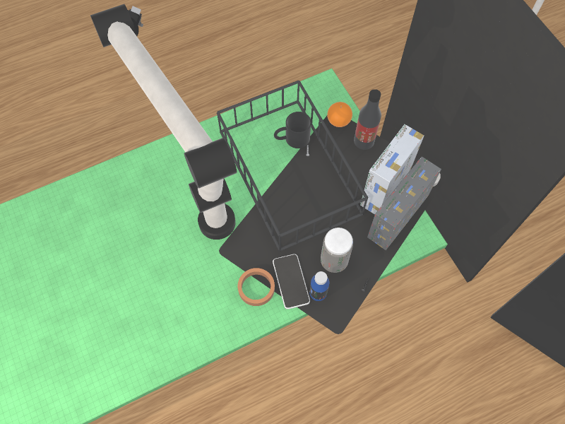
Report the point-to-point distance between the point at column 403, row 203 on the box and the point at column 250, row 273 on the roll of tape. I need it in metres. 0.4 metres
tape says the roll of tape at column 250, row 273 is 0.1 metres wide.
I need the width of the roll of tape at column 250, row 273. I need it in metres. 0.1 metres
